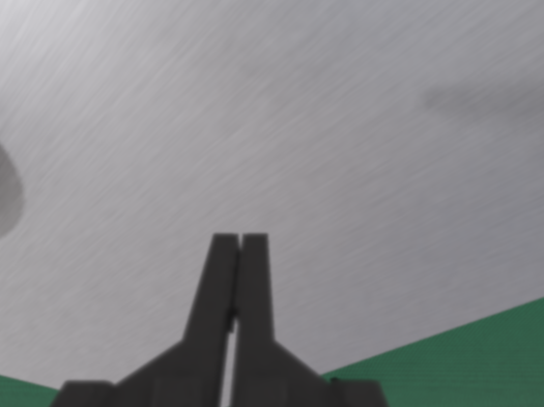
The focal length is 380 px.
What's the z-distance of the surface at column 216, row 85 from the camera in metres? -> 0.148
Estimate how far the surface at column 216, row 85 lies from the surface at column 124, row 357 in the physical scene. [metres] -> 0.277
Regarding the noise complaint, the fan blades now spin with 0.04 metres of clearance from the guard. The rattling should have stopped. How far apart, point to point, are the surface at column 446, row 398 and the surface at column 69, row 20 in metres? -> 2.855
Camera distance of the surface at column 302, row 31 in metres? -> 0.133
